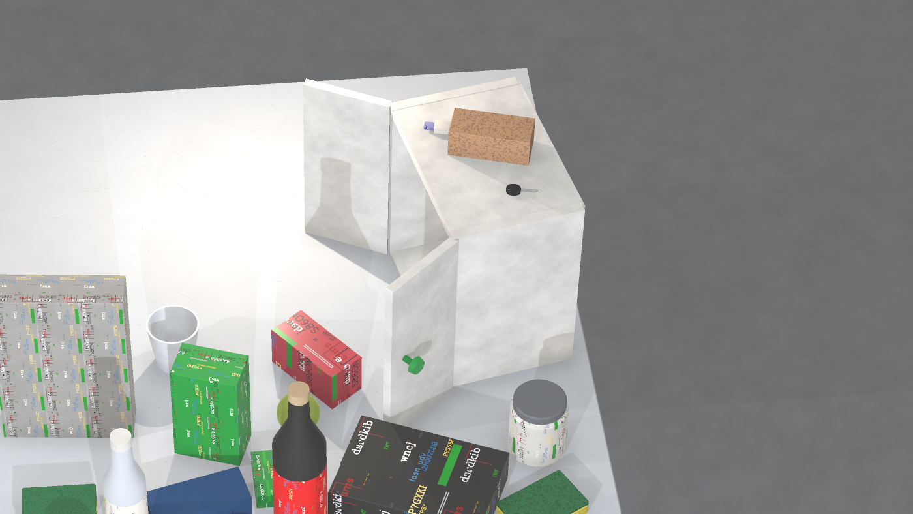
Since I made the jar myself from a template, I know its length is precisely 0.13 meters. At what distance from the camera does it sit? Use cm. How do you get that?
Actual size ≈ 13.0 cm (from the question)
Endpoints: (535, 466), (541, 380)
Size in pixels = sqrt((541 - 535)^2 + (466 - 380)^2) = 86 px
Focal length ≈ 2840 px
Depth = focal length * actual size / size in pixels = 2840 * 13.0 / 86 = 429.3 cm
